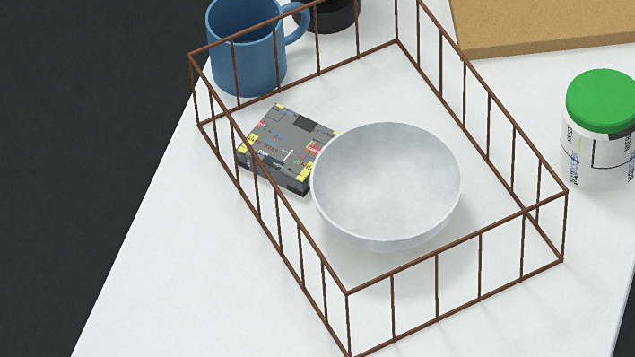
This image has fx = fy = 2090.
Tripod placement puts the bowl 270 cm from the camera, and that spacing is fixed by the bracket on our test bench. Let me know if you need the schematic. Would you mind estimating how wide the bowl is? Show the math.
Depth ≈ 270.0 cm (from the question)
Opposite edges: (310, 186), (462, 186)
Apparent size = 462 - 310 = 152 px
Actual size = depth · apparent size / focal length = 270.0 · 152 / 2090 = 19.6 cm
